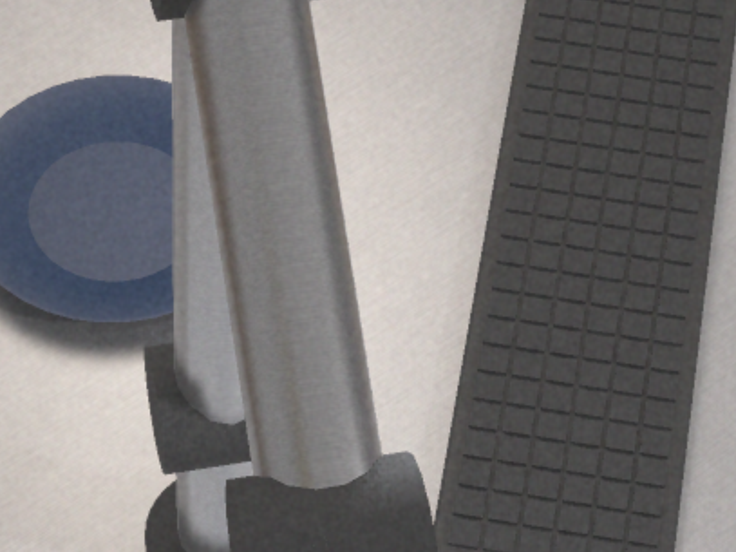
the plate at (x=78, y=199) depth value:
1763 mm
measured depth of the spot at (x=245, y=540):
1101 mm
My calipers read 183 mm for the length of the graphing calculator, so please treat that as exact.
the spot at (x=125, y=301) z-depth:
1711 mm
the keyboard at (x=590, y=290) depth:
1726 mm
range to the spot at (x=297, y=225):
1132 mm
